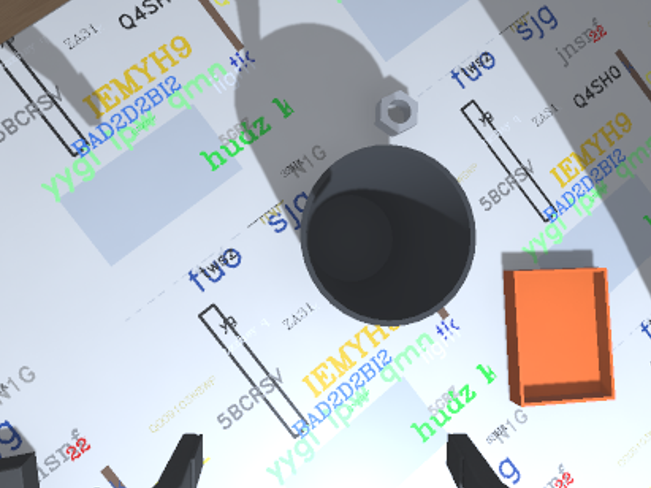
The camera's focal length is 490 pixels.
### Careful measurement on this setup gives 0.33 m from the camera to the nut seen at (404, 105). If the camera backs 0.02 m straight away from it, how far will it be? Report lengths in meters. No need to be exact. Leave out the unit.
0.35

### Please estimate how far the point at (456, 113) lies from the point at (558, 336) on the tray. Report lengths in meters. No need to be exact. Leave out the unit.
0.17

